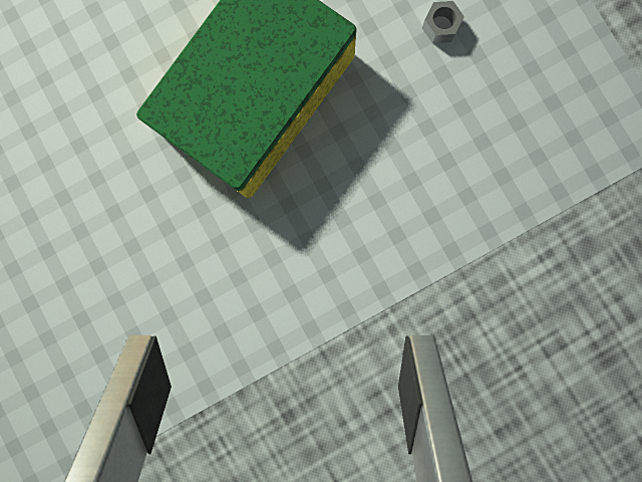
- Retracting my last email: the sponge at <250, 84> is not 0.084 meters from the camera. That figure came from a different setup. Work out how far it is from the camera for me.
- Approximately 0.246 meters.
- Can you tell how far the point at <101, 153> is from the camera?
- Approximately 0.282 meters.
